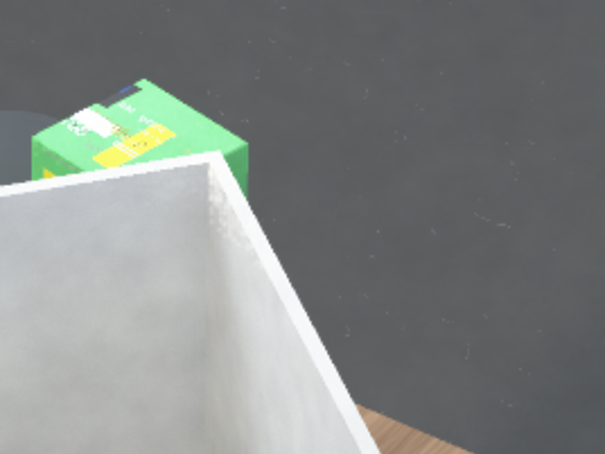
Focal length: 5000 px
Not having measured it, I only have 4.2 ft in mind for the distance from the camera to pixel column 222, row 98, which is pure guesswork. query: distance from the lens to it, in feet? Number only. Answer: 12.7
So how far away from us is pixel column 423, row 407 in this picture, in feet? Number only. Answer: 11.7
